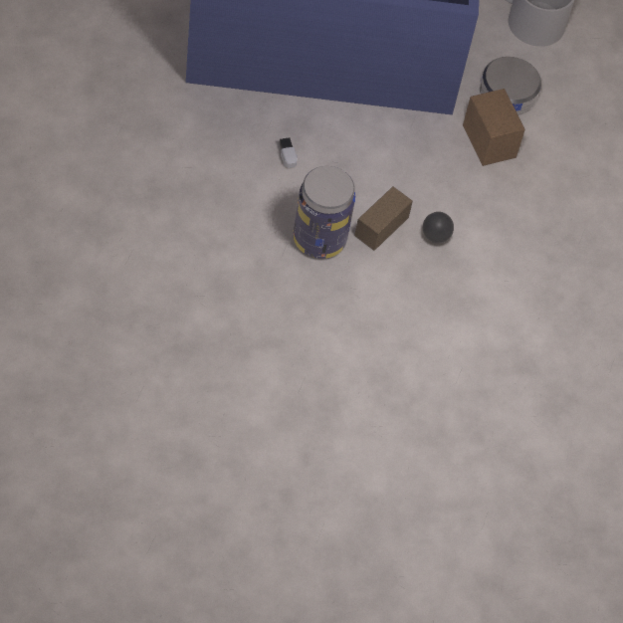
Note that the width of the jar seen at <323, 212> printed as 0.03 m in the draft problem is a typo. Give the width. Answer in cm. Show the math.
Distance from the camera: about 243.4 cm
Edge pixels: (297, 206), (352, 217)
Size in pixels = sqrt((352 - 297)^2 + (217 - 206)^2) = 56 px
Focal length: about 1870 px
Actual size = distance from the camera * size in pixels / focal length = 243.4 * 56 / 1870 = 7.3 cm
